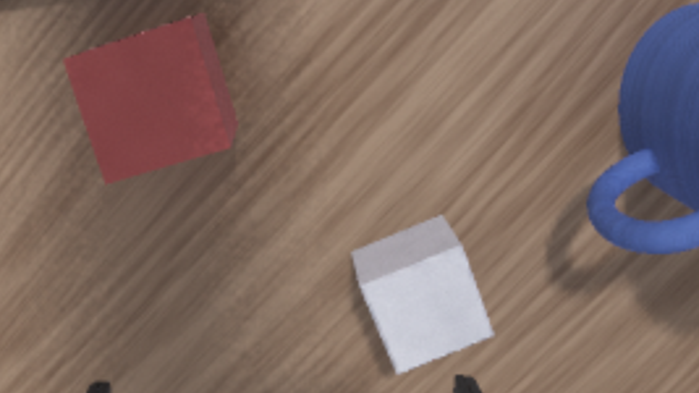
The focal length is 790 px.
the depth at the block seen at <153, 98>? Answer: 9.3 inches
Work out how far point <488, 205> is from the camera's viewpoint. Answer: 11.8 inches
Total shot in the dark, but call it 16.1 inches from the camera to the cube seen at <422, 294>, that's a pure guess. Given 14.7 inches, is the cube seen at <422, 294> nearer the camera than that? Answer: yes
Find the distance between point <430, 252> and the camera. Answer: 10.6 inches
